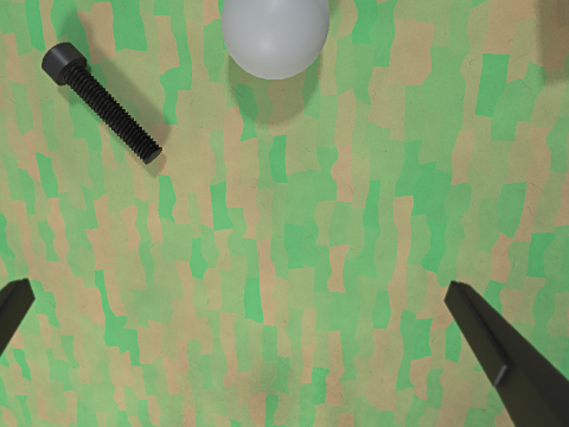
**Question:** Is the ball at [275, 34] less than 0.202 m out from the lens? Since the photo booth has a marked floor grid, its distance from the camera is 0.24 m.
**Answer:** No.

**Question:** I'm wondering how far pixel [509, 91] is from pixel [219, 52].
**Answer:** Approximately 0.209 m.

